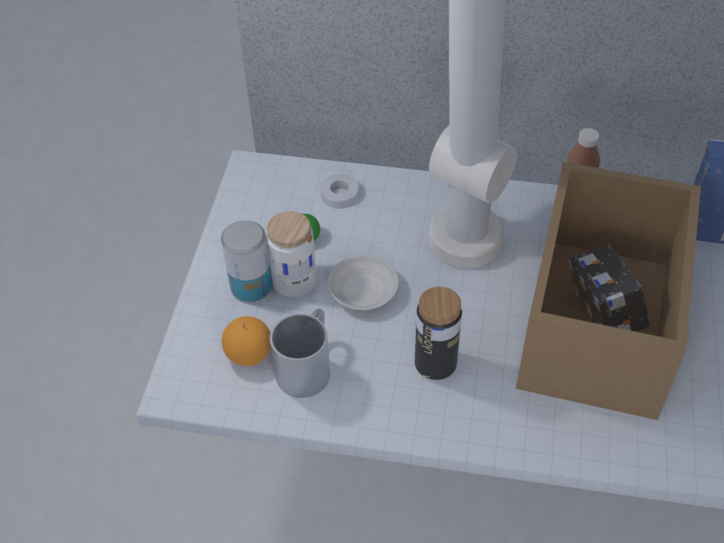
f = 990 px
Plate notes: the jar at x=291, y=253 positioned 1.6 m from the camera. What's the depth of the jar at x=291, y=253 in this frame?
You said it's 1.6 m.

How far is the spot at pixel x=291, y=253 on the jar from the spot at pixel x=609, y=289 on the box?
I get 0.51 m.

